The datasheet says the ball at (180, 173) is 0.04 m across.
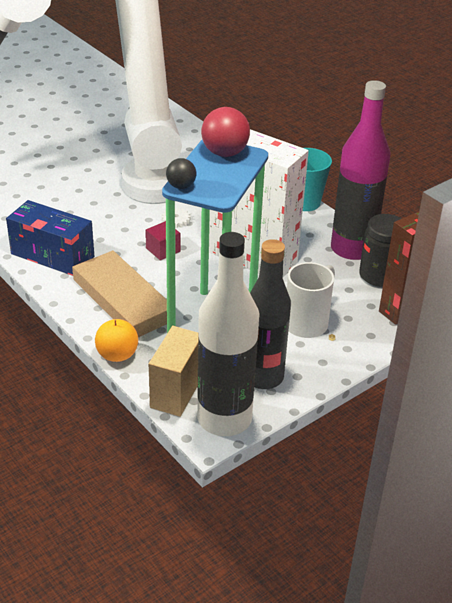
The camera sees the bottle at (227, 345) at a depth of 1.23 m.
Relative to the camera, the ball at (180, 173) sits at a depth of 1.28 m.
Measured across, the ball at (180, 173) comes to 0.04 m.
